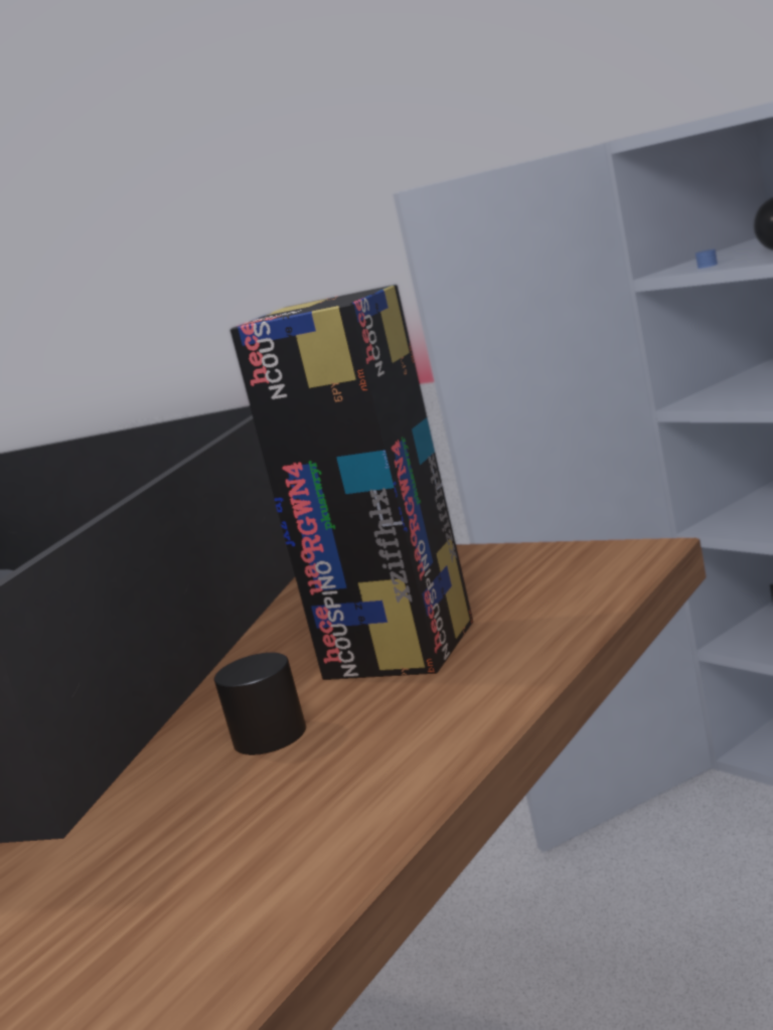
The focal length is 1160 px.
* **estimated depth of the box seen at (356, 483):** 59 centimetres
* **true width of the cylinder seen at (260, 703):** 4 centimetres
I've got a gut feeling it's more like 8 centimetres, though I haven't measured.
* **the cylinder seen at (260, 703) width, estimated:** 4 centimetres
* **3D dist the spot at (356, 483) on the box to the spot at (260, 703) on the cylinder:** 12 centimetres
